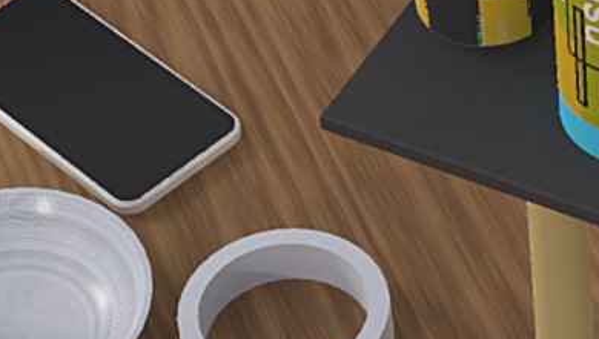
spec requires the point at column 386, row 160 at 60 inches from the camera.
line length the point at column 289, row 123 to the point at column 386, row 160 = 2.1 inches
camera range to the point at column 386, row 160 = 49.9 inches
